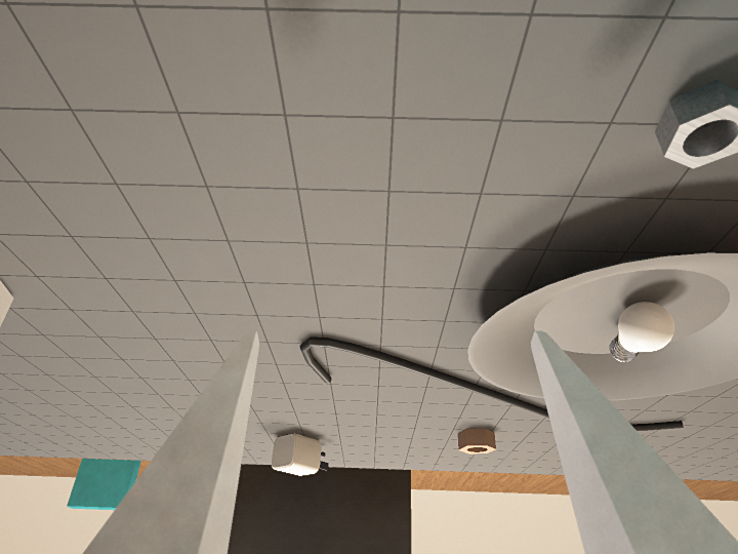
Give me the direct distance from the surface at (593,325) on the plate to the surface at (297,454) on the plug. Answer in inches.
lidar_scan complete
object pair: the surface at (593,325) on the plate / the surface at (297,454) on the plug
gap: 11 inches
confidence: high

Taking depth into account, the surface at (593,325) on the plate and the surface at (297,454) on the plug are 11 inches apart.

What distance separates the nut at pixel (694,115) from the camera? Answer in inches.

The z-distance from the camera to the nut at pixel (694,115) is 5.2 inches.

